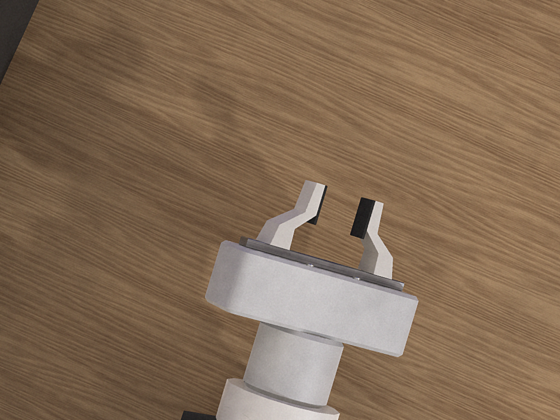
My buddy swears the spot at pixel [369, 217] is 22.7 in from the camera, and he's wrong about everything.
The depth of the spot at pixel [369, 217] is 39.1 in.
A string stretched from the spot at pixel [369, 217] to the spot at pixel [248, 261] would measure 3.7 in.
